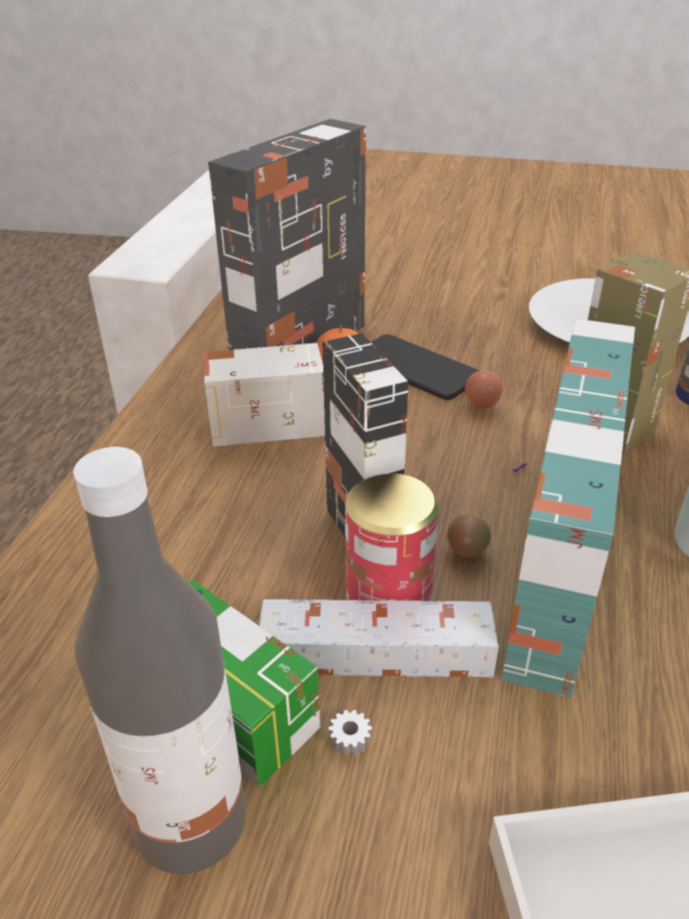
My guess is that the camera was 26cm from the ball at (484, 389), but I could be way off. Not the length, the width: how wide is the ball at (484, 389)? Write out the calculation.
Depth ≈ 92.2 cm
Edge pixels: (470, 402), (496, 376)
Span in the image = √((496 - 470)² + (402 - 376)²) = 37 px
Focal length ≈ 820 px
Physical span = depth × span in the image / focal length = 92.2 × 37 / 820 = 4.2 cm
